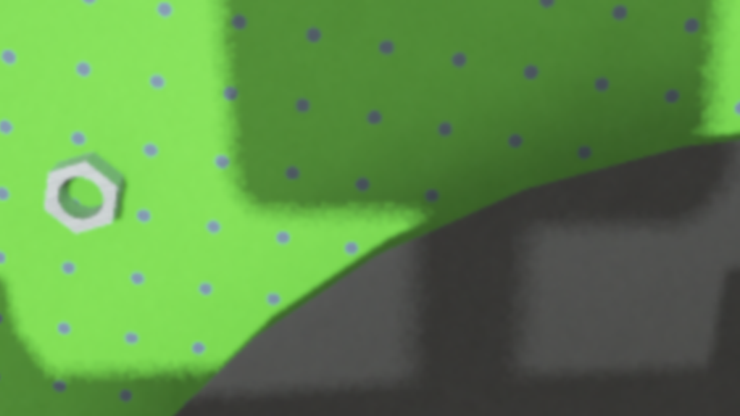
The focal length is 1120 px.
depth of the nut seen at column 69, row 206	163 millimeters
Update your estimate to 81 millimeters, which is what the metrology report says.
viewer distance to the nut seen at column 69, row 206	81 millimeters
